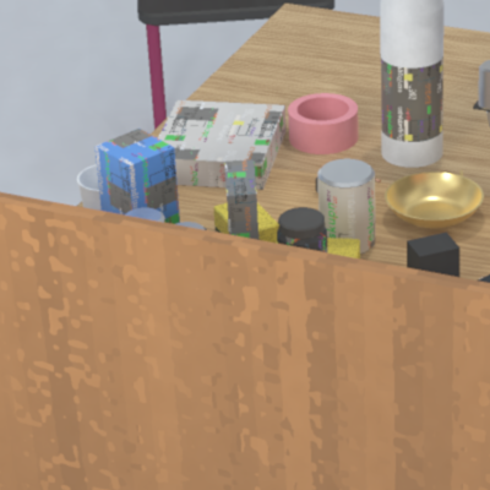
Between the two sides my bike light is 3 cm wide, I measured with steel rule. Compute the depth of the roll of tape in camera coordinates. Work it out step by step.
True span ≈ 9.7 cm
Endpoints: (289, 125), (357, 122)
Span in pixels = √((357 - 289)² + (125 - 122)²) = 68 px
Focal length ≈ 1890 px
Depth = focal length · true span / span in pixels = 1890 · 9.7 / 68 = 269.6 cm
